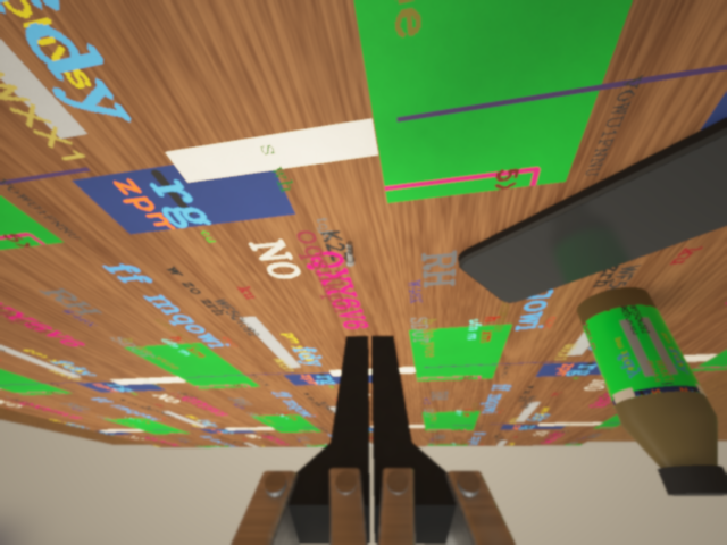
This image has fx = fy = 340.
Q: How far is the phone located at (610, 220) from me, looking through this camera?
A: The phone located at (610, 220) sits about 17.9 cm away.
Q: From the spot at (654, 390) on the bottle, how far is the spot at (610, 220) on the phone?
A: Around 11.2 cm, point to point.
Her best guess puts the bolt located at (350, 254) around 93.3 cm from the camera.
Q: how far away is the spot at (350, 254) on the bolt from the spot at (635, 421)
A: I get 20.3 cm.
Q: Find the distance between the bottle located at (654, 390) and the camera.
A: 20.4 cm.
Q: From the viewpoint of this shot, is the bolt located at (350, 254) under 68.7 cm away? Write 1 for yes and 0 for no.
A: 1
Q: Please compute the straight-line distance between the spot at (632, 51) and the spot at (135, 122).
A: It comes to 19.9 cm.
